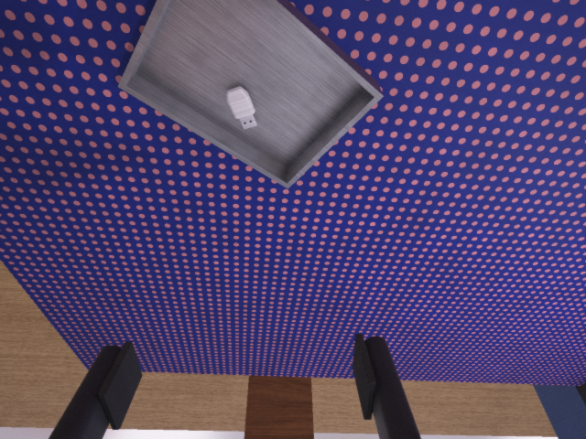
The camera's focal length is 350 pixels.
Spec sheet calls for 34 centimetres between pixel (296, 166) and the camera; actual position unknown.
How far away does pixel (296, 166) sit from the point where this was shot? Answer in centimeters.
33
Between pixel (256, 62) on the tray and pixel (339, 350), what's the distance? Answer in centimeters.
54
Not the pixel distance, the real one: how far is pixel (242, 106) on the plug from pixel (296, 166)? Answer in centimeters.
7
